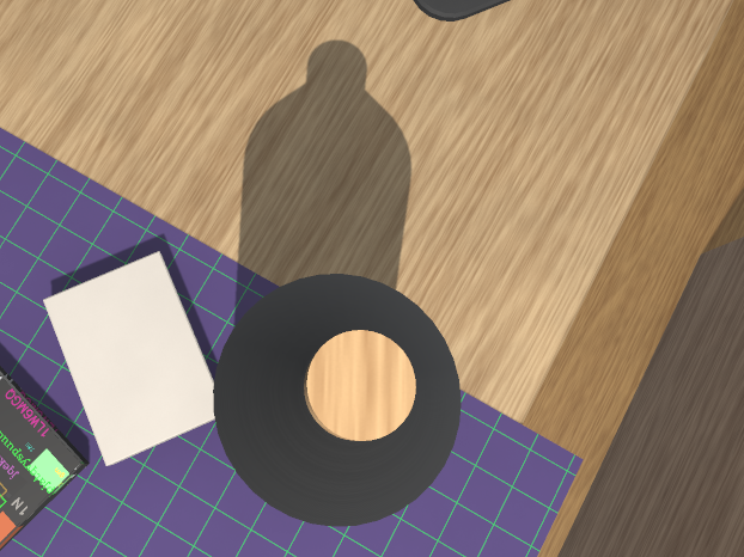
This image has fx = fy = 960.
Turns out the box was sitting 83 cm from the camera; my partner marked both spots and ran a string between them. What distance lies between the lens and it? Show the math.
Distance ~ 83.0 cm (as stated)
So the depth is 83.0 cm.
